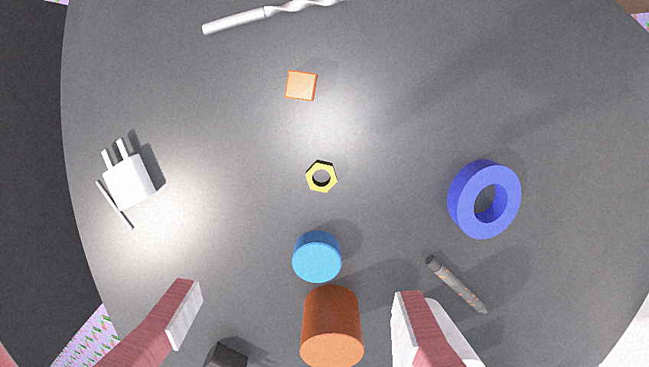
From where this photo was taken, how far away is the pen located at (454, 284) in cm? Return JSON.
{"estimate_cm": 21.7}
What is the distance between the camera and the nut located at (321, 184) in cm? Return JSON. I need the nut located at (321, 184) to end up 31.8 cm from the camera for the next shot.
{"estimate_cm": 19.5}
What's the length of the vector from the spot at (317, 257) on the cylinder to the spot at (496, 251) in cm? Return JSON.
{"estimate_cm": 16.5}
